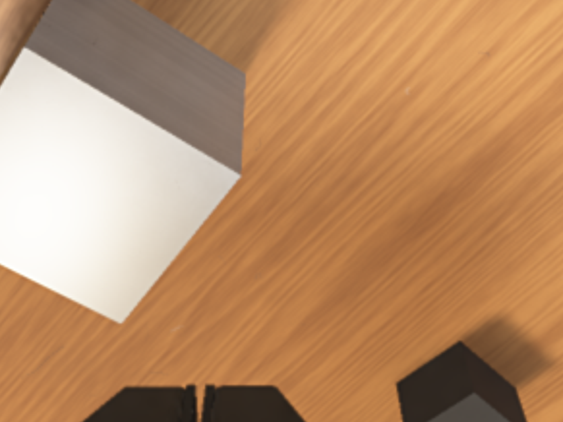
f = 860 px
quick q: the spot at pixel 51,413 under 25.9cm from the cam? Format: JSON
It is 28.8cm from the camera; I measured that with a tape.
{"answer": false}
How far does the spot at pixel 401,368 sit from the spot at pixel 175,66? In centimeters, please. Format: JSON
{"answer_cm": 13.4}
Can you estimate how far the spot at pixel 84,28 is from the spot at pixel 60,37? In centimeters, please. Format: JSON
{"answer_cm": 1}
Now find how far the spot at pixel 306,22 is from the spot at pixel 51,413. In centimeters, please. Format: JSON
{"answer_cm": 16.1}
